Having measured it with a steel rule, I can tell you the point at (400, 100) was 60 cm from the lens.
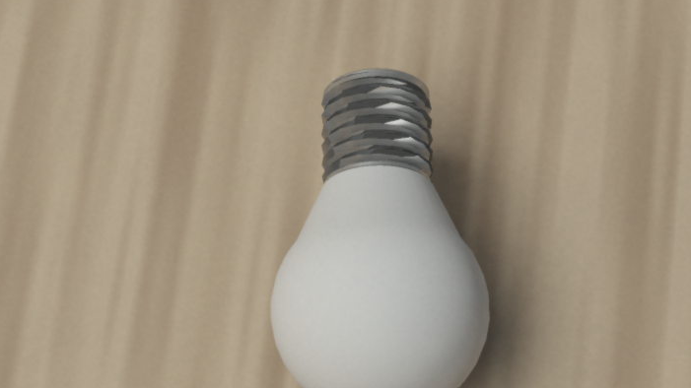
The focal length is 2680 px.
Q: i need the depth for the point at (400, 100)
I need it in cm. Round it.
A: 60 cm
